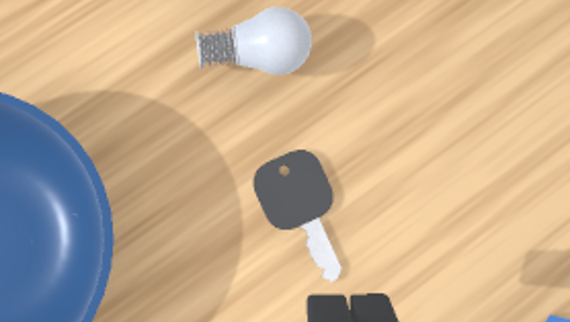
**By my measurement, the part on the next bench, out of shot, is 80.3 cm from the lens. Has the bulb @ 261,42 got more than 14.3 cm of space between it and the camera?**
Yes

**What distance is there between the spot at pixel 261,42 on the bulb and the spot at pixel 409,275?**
10.1 cm

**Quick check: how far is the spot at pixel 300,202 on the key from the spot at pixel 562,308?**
10.7 cm

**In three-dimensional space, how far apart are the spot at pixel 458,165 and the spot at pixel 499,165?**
1.6 cm

